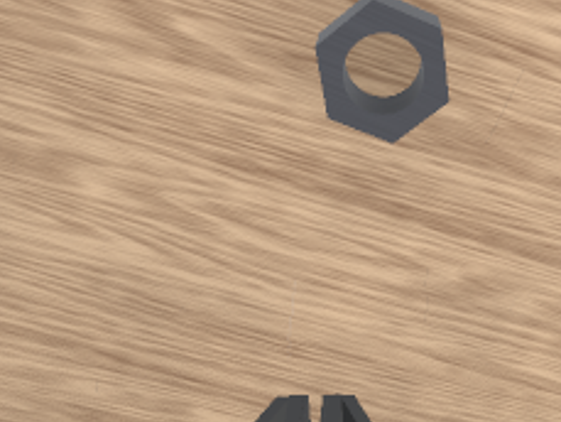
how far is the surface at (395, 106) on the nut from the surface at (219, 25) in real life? 6.2 cm.
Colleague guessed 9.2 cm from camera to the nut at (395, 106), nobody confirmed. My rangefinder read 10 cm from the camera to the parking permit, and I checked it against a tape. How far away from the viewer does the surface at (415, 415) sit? 32.5 cm.
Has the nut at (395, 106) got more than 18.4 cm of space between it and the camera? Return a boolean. True
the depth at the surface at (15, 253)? 31.4 cm.
